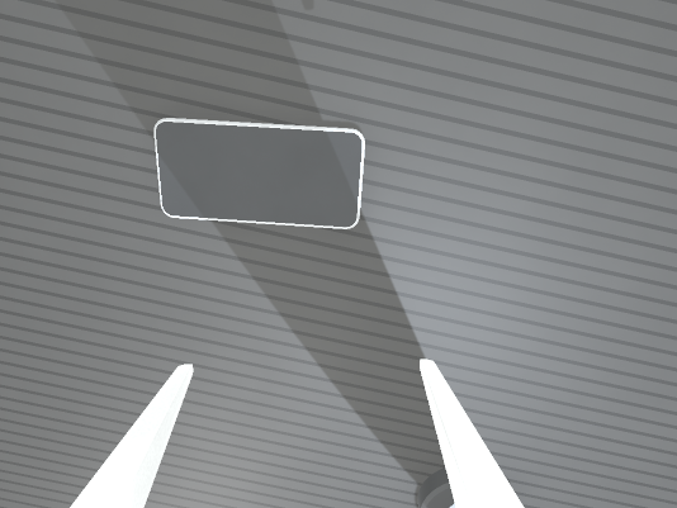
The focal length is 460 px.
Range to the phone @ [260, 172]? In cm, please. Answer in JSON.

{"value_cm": 32.3}

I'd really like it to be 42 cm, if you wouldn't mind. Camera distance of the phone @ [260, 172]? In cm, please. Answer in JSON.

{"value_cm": 32.3}

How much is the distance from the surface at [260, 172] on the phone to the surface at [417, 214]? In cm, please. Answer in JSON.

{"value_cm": 11.8}

